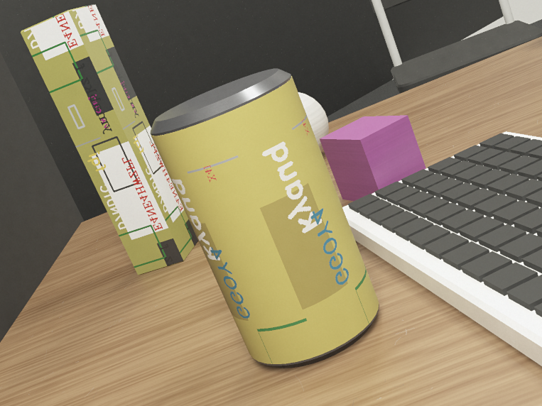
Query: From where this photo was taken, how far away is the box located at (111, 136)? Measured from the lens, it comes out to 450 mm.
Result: 450 mm.
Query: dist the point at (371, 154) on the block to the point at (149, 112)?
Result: 3096 mm.
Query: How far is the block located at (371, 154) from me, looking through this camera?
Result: 414 mm.
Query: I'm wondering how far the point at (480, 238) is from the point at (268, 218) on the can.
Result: 88 mm.
